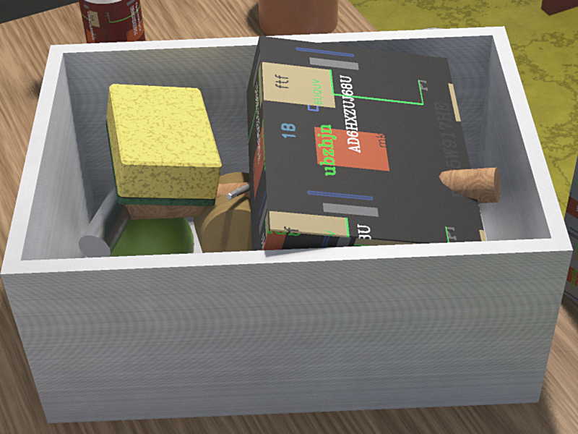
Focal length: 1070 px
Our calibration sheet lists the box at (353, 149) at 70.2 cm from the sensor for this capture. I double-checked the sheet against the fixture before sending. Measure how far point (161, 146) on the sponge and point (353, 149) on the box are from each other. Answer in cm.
13.3 cm.
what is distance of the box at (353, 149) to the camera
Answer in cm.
70.2 cm.
